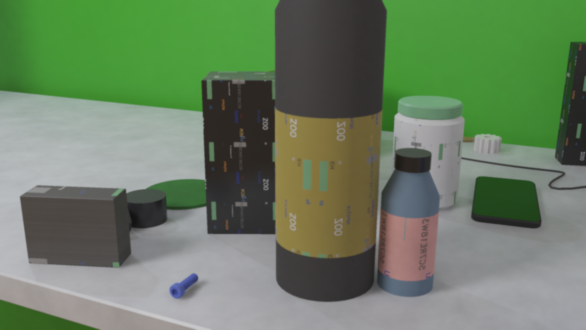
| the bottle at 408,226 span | 12.5 centimeters |
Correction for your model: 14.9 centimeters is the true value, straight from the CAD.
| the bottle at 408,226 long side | 14.9 centimeters |
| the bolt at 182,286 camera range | 59.4 centimeters |
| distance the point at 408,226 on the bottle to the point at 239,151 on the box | 23.6 centimeters |
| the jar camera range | 79.1 centimeters |
